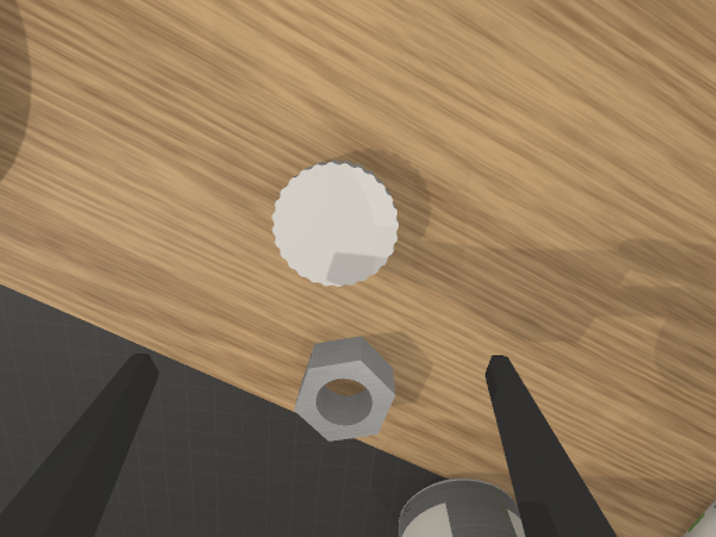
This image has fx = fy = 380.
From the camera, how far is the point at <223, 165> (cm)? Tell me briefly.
It's 15.2 centimetres away.

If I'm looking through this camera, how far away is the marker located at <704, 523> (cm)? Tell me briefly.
The depth is 20.2 centimetres.

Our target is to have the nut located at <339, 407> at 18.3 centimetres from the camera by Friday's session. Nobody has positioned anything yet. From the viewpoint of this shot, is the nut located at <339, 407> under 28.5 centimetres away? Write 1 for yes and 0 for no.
1

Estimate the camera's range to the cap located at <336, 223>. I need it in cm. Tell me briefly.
Somewhere near 14.3 centimetres.

